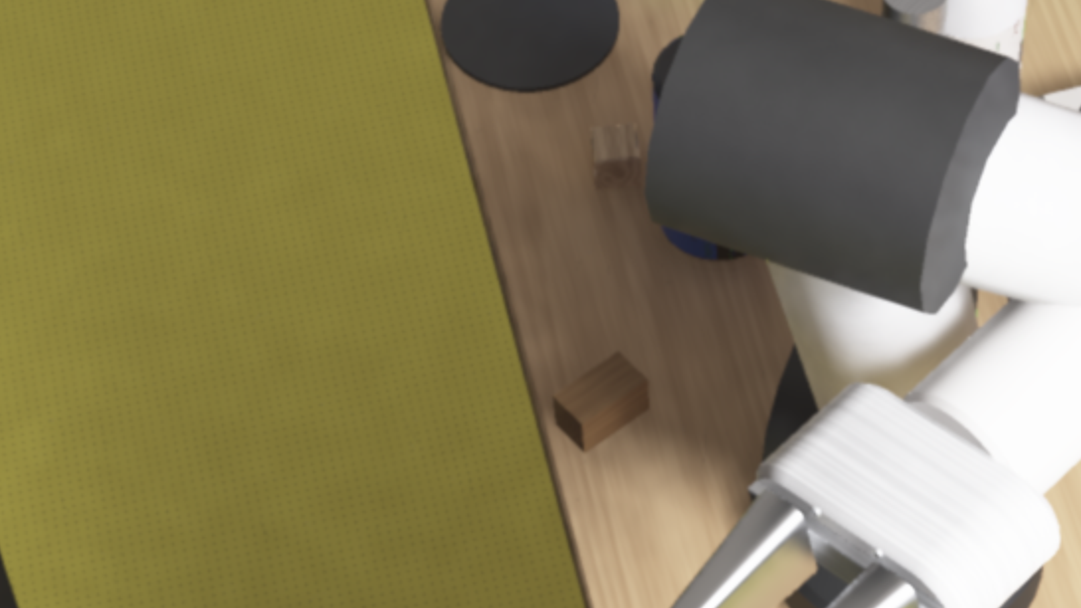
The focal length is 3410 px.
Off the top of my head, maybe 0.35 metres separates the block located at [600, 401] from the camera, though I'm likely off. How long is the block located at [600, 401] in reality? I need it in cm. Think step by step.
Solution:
Distance from the camera ≈ 175.6 cm
Edges: (562, 429), (640, 375)
Apparent size = √((640 - 562)² + (429 - 375)²) = 95 px
Physical size = distance from the camera × apparent size / focal length = 175.6 × 95 / 3410 = 4.9 cm
